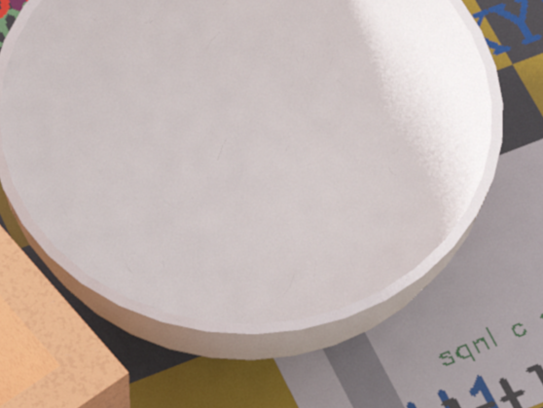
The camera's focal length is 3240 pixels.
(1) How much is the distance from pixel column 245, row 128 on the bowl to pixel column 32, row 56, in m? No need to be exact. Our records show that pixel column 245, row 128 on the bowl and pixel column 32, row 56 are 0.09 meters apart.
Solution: 0.09
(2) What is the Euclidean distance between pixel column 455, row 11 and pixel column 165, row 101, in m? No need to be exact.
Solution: 0.12
